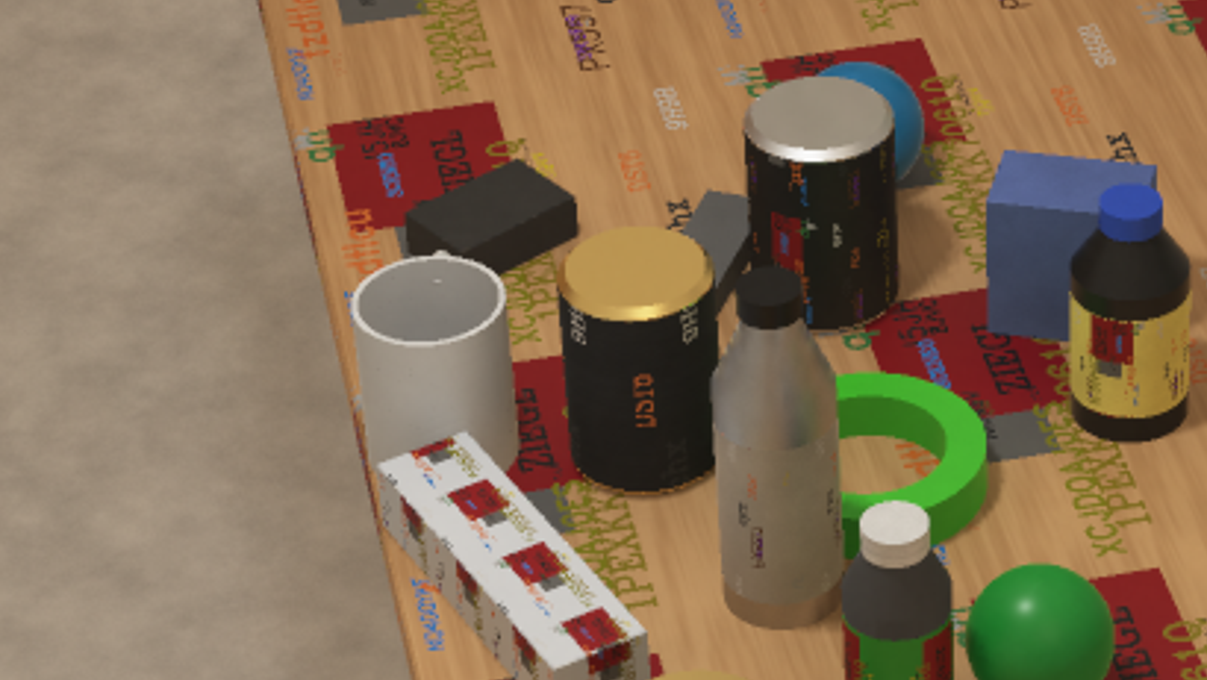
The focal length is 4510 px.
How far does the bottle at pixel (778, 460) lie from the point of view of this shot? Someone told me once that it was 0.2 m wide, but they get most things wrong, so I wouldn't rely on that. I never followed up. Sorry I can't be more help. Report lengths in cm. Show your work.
Actual size ≈ 5.4 cm
Edges: (717, 451), (837, 444)
Apparent size = √((837 − 717)² + (451 − 444)²) = 120 px
Distance = focal length × actual size / apparent size = 4510 × 5.4 / 120 = 202.9 cm
